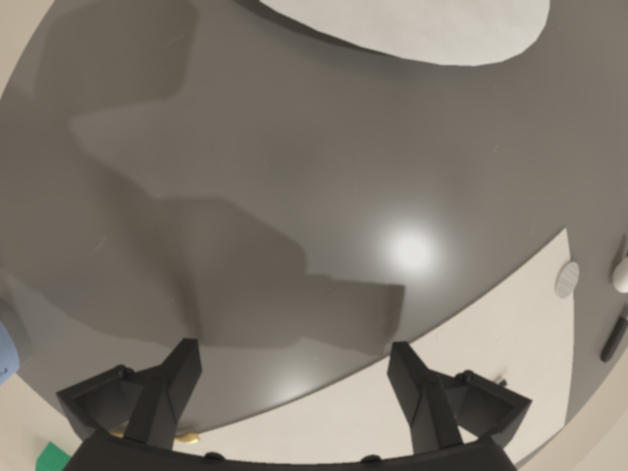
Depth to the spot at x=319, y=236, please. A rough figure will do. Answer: Looks like 5 inches.
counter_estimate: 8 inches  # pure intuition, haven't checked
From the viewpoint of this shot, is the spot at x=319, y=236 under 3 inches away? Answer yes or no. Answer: No
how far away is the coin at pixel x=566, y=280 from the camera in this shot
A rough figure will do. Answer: It's 5 inches away.
